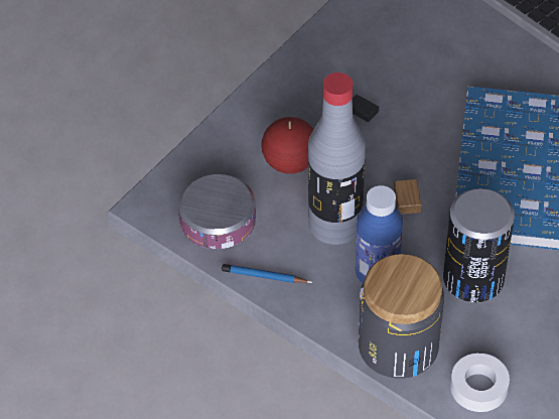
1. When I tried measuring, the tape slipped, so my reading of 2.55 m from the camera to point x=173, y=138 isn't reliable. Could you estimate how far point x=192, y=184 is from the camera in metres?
Around 1.85 m.
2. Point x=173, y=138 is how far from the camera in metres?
Around 2.85 m.
